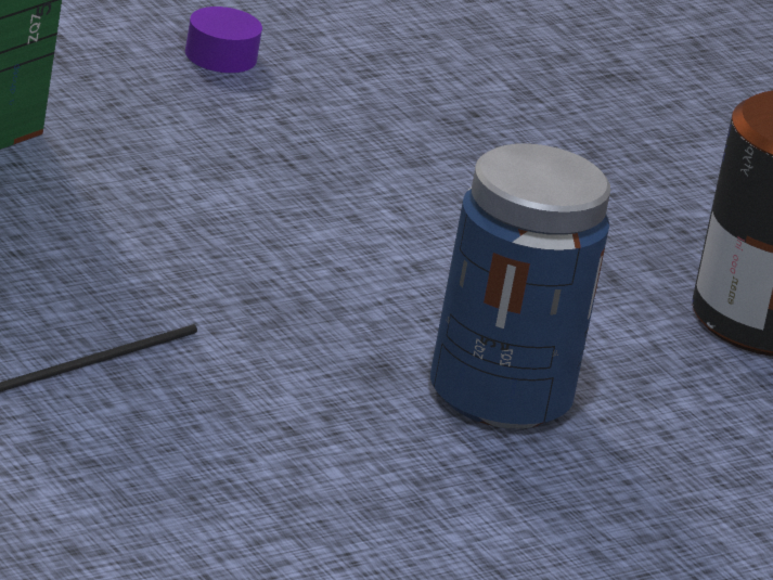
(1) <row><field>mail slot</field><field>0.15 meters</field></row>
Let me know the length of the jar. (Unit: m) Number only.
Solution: 0.13
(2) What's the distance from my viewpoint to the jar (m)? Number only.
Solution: 2.2
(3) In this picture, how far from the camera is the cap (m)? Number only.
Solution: 2.52
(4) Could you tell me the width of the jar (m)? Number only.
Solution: 0.07
